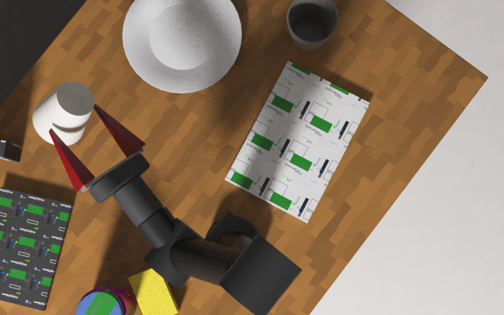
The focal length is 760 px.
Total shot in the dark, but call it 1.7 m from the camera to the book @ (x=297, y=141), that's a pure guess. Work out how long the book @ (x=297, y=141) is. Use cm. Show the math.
Depth ≈ 135.5 cm
Edge pixels: (266, 201), (328, 81)
Size in the image = √((328 − 266)² + (201 − 81)²) = 135 px
Actual size = depth × size in the image / focal length = 135.5 × 135 / 760 = 24.1 cm
